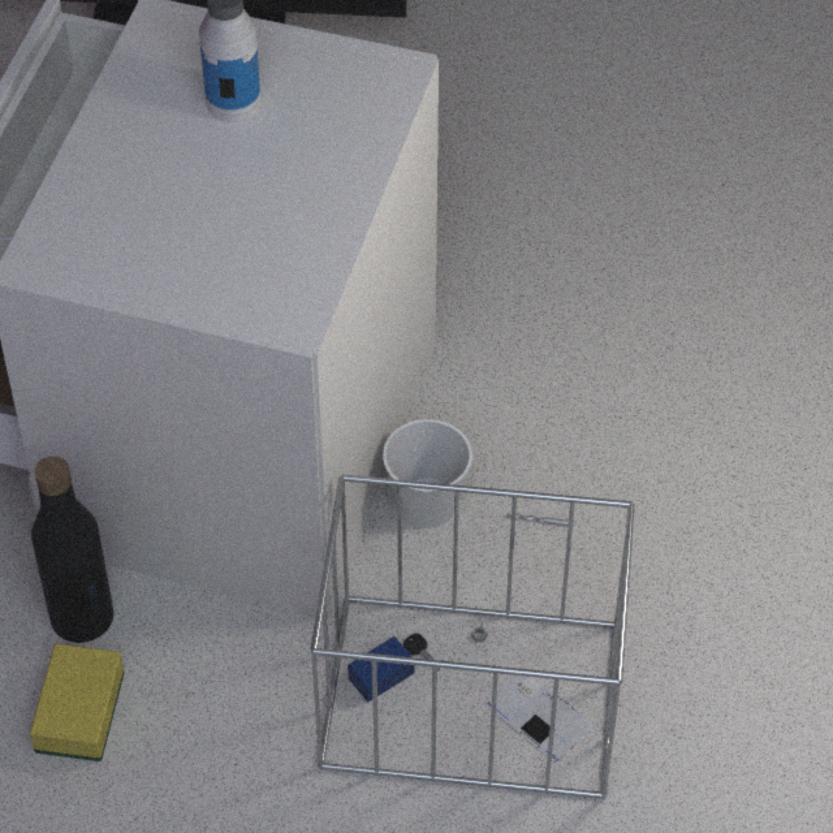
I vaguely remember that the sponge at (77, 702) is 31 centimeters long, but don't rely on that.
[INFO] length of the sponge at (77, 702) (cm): 10
